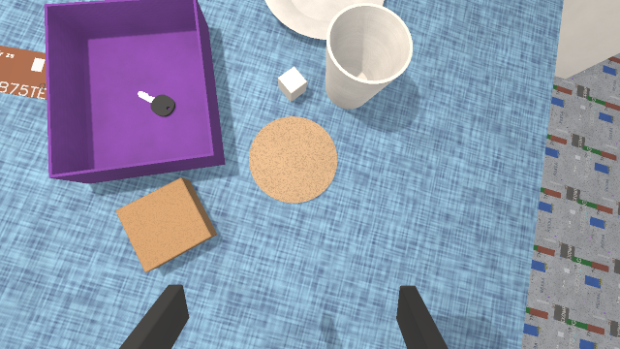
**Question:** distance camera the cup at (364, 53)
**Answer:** 11.6 inches.

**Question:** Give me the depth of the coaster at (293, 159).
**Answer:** 11.6 inches.

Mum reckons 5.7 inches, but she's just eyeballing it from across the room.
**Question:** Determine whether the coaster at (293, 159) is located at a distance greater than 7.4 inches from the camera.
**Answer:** Yep.

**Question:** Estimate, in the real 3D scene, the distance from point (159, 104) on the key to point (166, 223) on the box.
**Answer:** 5.3 inches.

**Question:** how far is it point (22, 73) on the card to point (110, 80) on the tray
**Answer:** 3.7 inches.

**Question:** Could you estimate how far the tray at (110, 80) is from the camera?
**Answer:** 11.4 inches.

